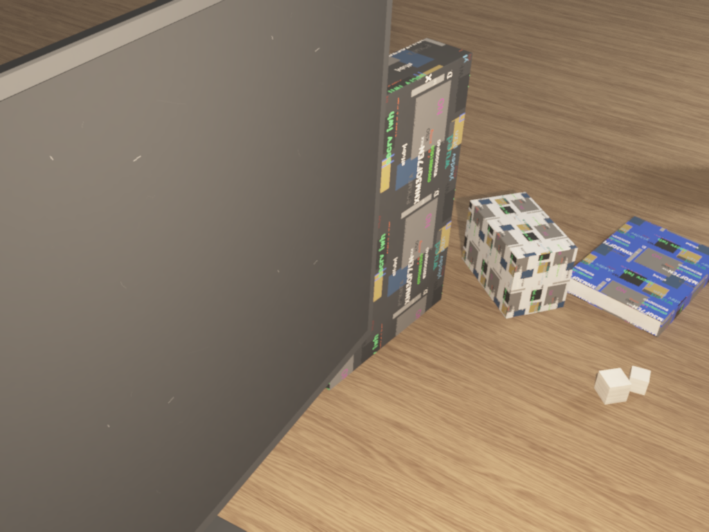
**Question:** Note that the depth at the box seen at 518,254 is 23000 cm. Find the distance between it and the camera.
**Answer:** It looks closer to 84.6 cm, so I'd double-check that 23000 cm.

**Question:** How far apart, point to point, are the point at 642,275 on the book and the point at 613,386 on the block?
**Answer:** ~19.8 cm

